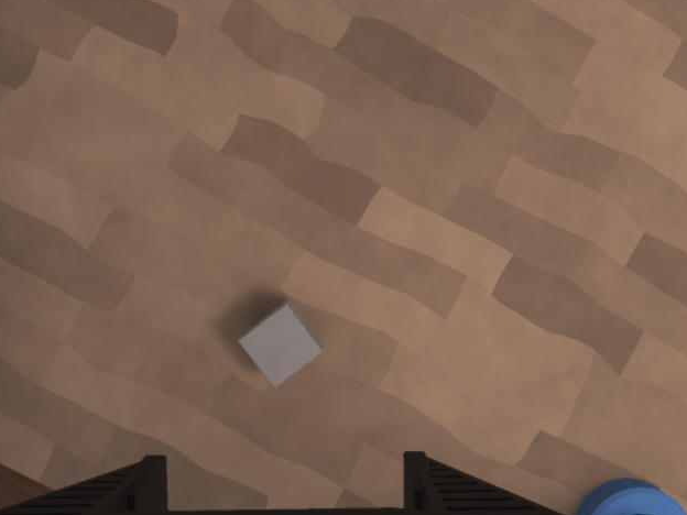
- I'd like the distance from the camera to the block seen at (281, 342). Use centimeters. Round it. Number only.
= 36
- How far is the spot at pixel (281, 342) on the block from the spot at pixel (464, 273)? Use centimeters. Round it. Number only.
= 15
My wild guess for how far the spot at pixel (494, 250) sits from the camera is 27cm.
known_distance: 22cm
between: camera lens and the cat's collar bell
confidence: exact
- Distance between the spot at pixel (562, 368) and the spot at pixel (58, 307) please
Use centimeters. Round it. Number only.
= 39
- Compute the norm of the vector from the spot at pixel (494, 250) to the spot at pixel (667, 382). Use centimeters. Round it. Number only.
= 18
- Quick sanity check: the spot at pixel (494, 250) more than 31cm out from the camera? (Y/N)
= Y
